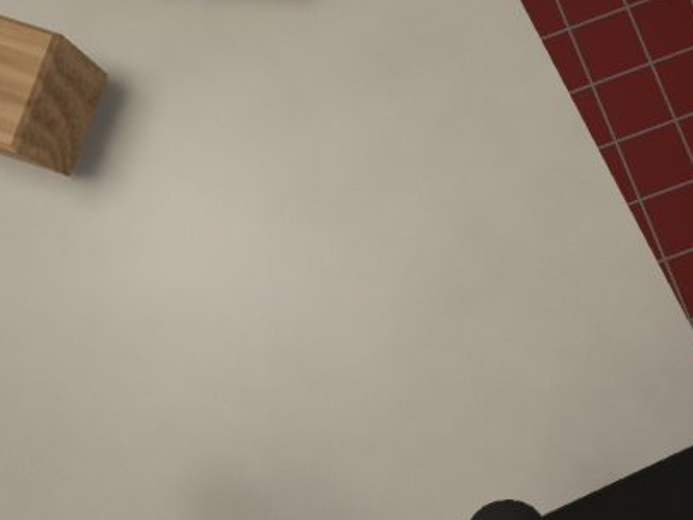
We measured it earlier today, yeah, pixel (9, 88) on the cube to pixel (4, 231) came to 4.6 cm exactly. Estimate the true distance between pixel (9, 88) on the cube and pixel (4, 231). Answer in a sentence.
The stated value is 4.6 cm.
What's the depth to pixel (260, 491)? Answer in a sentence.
That's 19 cm.
